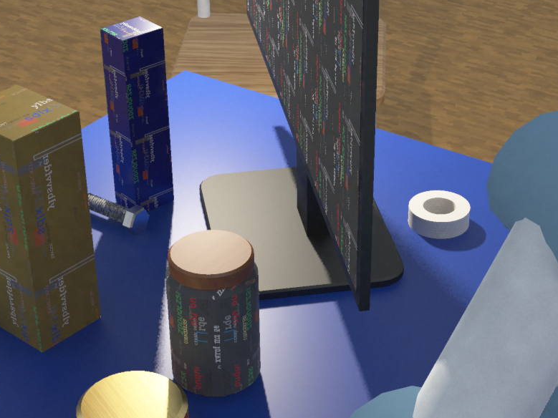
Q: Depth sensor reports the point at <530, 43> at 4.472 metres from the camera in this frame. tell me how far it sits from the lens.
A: Along the camera's viewing axis, the point at <530, 43> is 4.472 metres out.
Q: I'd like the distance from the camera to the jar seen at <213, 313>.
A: The depth of the jar seen at <213, 313> is 1.137 metres.
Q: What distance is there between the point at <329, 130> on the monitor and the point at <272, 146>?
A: Measured in 3D, the distance from the point at <329, 130> on the monitor to the point at <272, 146> is 0.471 metres.
